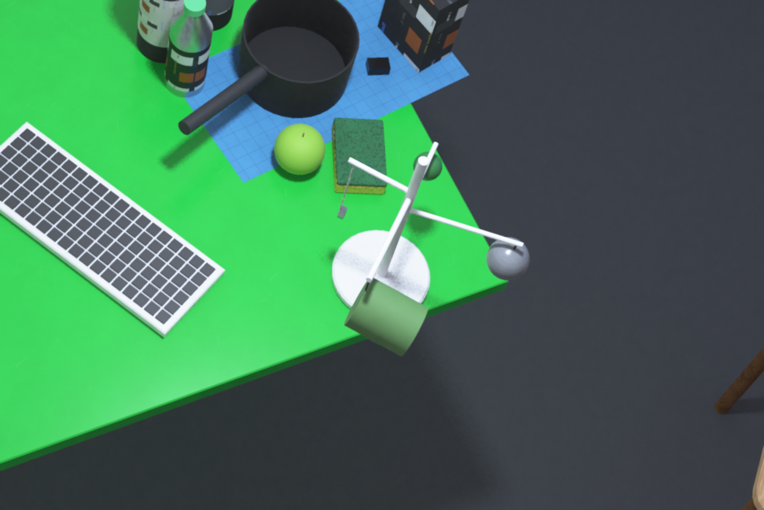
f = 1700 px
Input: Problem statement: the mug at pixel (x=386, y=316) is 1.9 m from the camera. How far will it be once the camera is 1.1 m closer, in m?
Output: It works out to 0.8 m.
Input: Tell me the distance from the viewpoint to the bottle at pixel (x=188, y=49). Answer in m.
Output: 2.14 m.
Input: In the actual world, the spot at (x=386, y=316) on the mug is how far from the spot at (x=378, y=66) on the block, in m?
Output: Straight line: 0.5 m.
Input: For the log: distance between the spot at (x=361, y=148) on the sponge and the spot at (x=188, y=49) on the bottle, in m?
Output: 0.26 m
